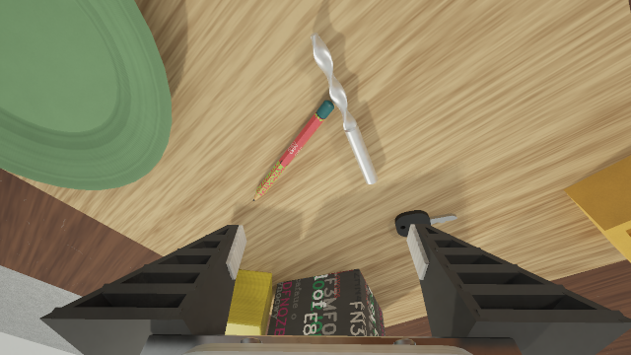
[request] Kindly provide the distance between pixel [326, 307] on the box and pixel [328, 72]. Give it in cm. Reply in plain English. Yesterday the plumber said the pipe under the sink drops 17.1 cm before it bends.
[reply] Straight-line distance, pixel [326, 307] on the box to pixel [328, 72]: 20 cm.
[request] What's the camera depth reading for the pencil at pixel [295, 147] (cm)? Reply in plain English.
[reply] Measured from the camera, the pencil at pixel [295, 147] is 17.3 cm away.
